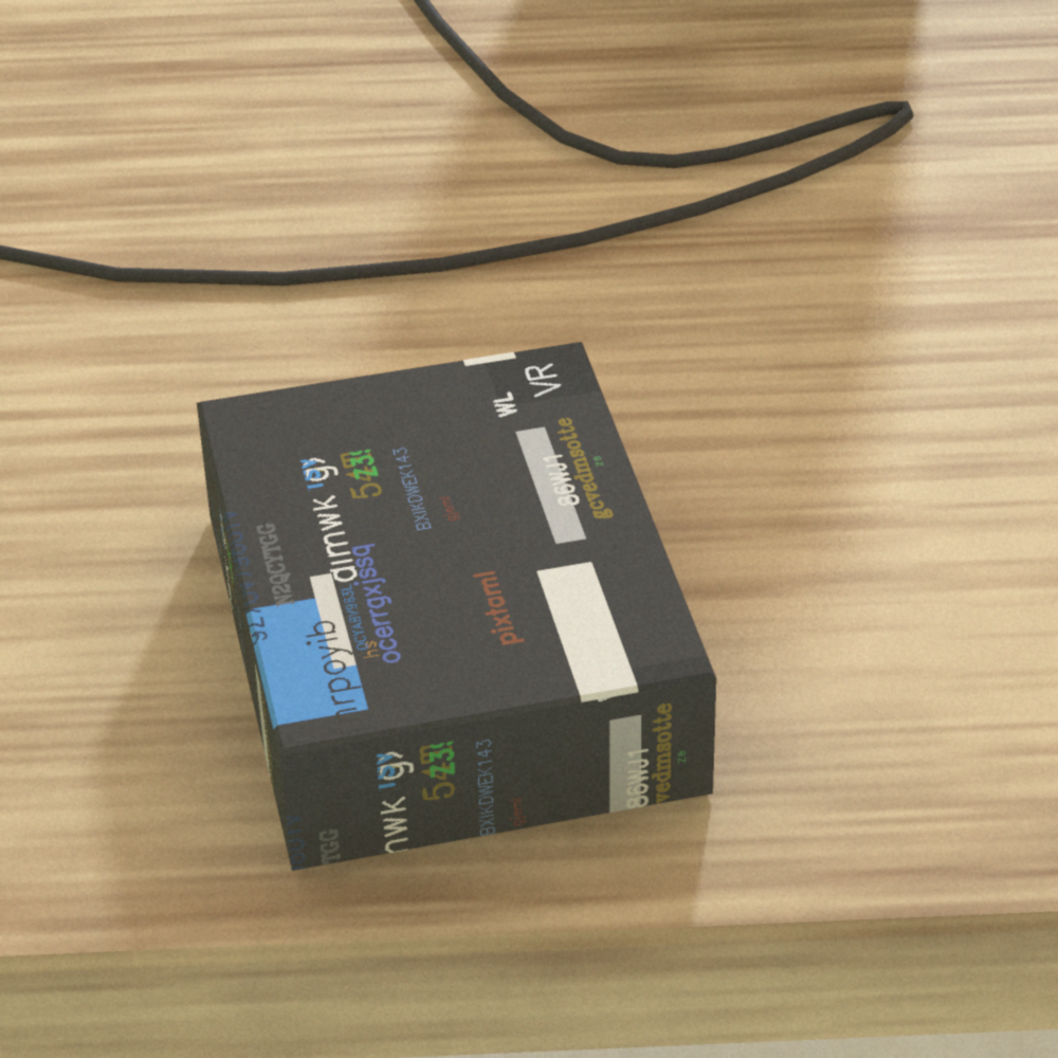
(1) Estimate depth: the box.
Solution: Approx. 51.1cm
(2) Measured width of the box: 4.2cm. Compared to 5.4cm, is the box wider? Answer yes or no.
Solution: No
